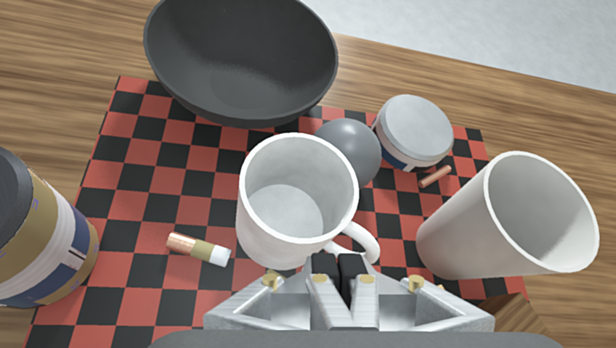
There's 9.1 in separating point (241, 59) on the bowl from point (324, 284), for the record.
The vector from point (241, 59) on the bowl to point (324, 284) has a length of 9.1 in.
